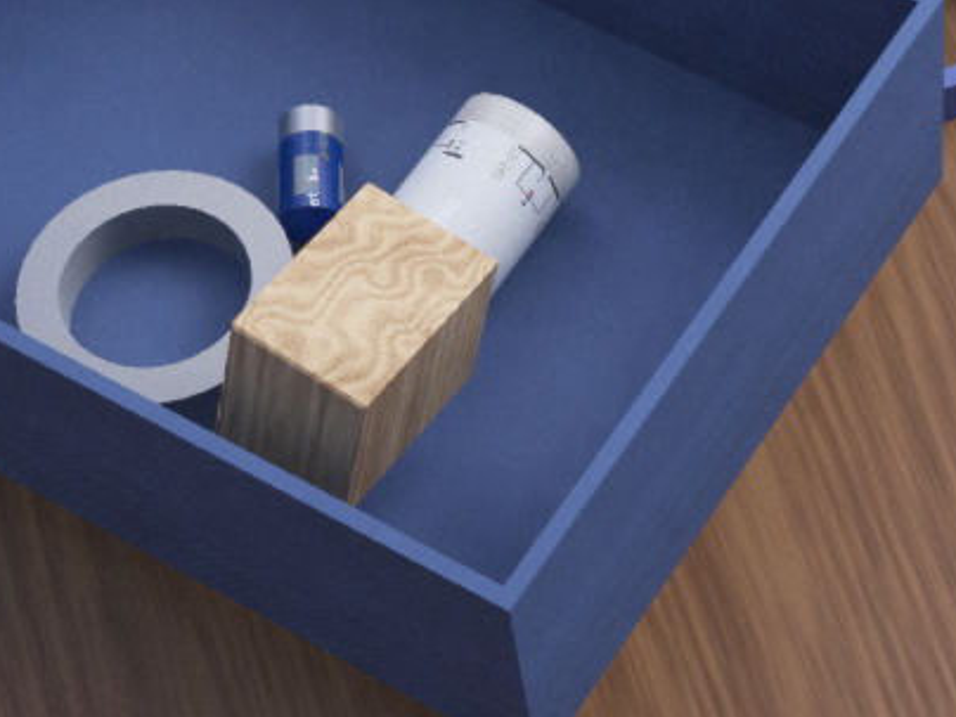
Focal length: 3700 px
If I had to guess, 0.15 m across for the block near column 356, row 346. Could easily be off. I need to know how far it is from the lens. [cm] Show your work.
Actual span ~ 10.6 cm
Edge pixels: (258, 455), (452, 235)
Span in the image = sqrt((452 - 258)**2 + (455 - 235)**2) = 293 px
Distance = focal length * actual span / span in the image = 3700 * 10.6 / 293 = 133.9 cm
